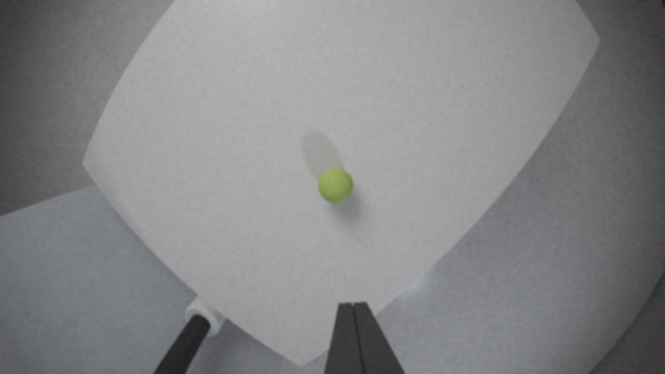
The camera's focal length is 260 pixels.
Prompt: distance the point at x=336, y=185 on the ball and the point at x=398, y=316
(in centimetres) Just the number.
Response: 123.6

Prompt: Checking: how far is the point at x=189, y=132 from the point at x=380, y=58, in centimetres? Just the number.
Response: 36.5

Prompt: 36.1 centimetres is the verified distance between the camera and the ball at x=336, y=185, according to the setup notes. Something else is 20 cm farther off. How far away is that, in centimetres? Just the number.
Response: 56.1

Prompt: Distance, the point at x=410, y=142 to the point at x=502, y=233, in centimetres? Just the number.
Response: 108.2

